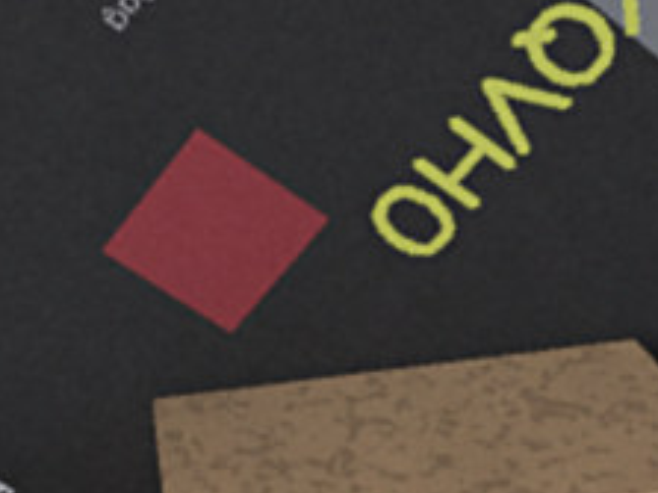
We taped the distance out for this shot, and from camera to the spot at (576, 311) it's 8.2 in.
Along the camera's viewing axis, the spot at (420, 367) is 8.1 in out.
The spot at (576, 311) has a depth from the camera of 8.2 in.
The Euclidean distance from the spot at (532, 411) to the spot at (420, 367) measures 0.9 in.
